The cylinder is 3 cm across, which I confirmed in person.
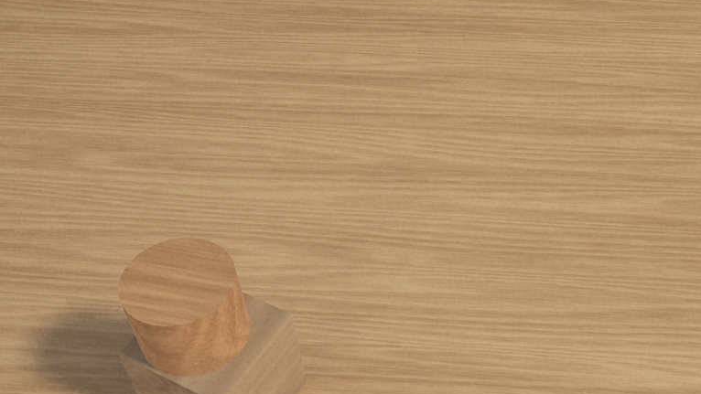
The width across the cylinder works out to 3 cm.
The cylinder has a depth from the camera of 26 cm.
